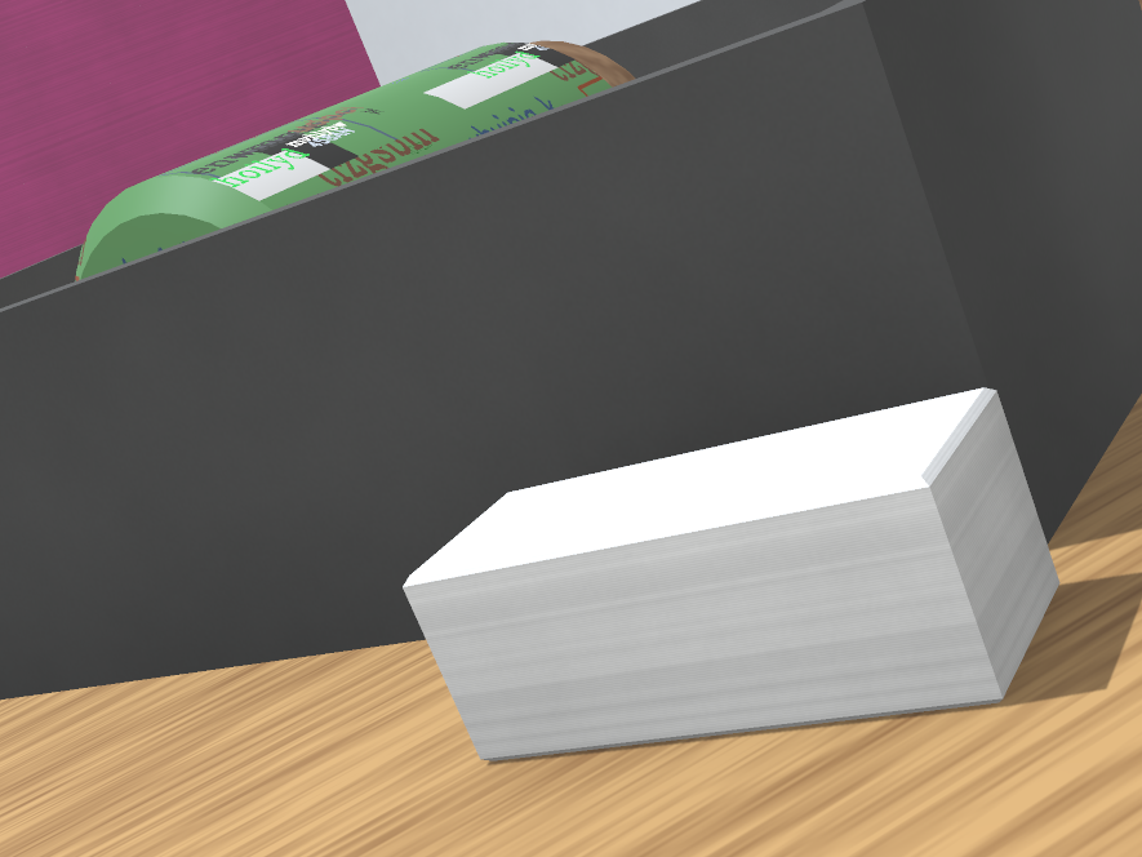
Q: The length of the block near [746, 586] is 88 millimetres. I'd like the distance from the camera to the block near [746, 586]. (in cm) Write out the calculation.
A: True span: about 8.8 cm (given)
Edge pixels: (439, 666), (1042, 533)
Apparent span = sqrt((1042 - 439)^2 + (666 - 533)^2) = 617 px
Focal length: about 1680 px
Distance from the camera = focal length * true span / apparent span = 1680 * 8.8 / 617 = 24.0 cm
